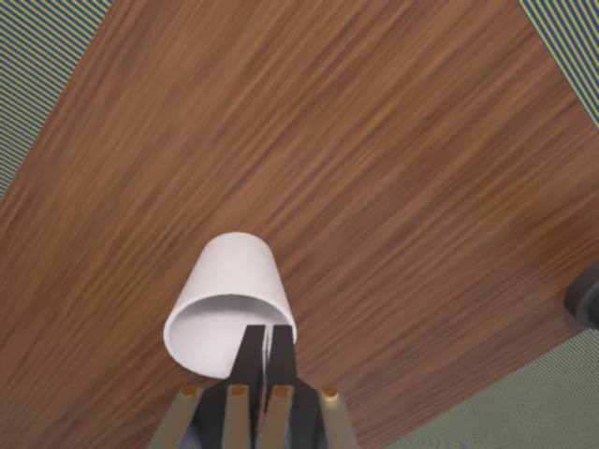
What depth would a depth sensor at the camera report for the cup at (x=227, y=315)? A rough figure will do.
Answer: ~30 cm
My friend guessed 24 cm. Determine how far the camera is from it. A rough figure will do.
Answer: ~30 cm
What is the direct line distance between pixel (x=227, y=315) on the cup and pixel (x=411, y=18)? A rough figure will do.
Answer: ~25 cm
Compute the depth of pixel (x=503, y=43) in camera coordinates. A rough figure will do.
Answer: ~24 cm
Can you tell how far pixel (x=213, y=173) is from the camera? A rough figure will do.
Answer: ~27 cm
